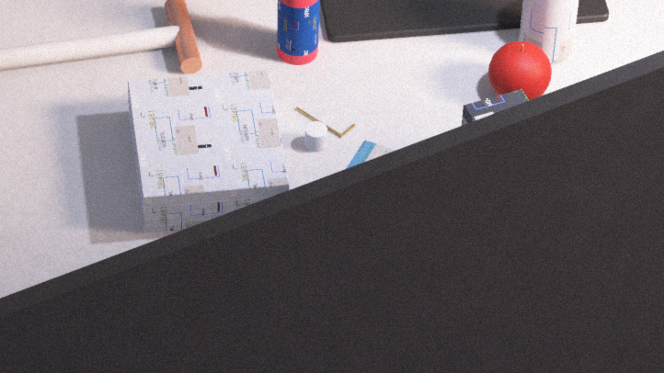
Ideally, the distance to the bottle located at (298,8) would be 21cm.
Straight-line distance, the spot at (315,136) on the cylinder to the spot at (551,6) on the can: 32cm.
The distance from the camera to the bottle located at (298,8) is 325cm.
